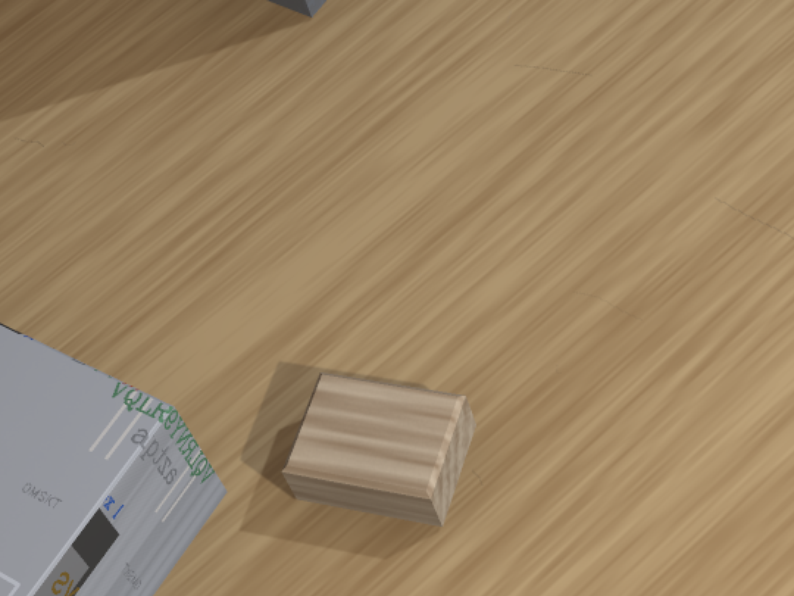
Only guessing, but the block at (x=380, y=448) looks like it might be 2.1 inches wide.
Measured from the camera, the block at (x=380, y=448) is 16.1 inches away.
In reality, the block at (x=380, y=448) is 1.6 inches wide.
